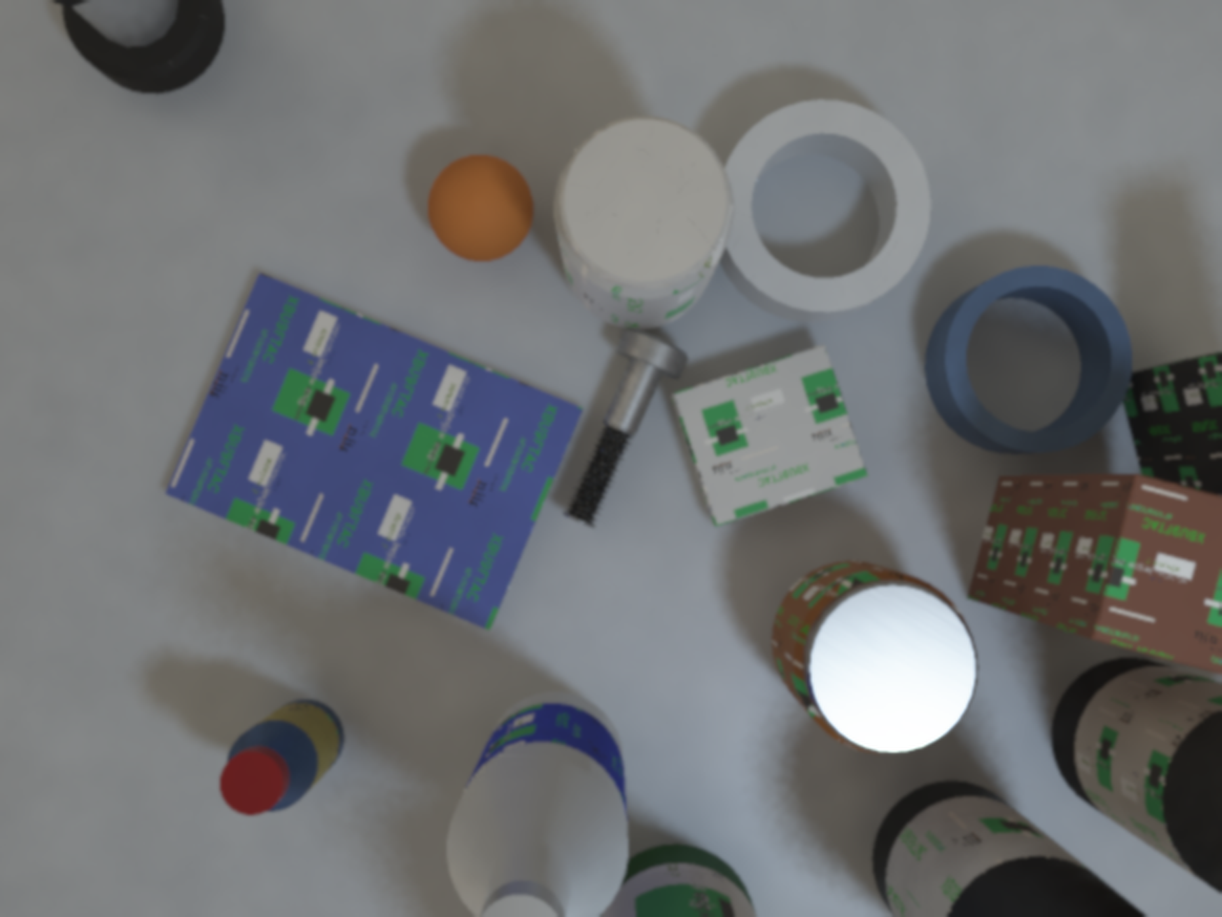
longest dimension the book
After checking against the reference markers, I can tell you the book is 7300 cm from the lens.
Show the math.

7300 cm can't be right, so I'll go by the picture.
Depth ≈ 76.2 cm
Edge pixels: (213, 383), (535, 519)
Size in the image = √((535 - 213)² + (519 - 383)²) = 350 px
Focal length ≈ 1390 px
Physical size = depth × size in the image / focal length = 76.2 × 350 / 1390 = 19.2 cm
